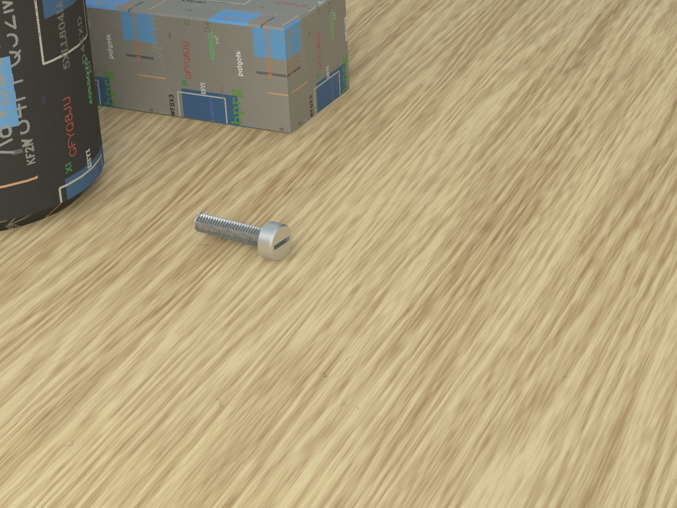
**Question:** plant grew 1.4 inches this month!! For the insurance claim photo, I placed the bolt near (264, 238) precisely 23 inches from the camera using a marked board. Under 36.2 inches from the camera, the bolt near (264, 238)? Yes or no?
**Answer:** yes

